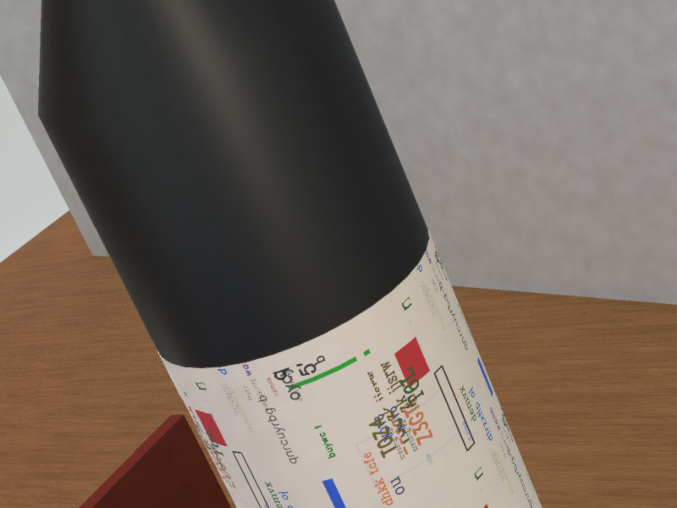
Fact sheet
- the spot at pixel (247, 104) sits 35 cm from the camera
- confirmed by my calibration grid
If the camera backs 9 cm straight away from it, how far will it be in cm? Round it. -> 44 cm
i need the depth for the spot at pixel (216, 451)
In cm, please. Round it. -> 41 cm
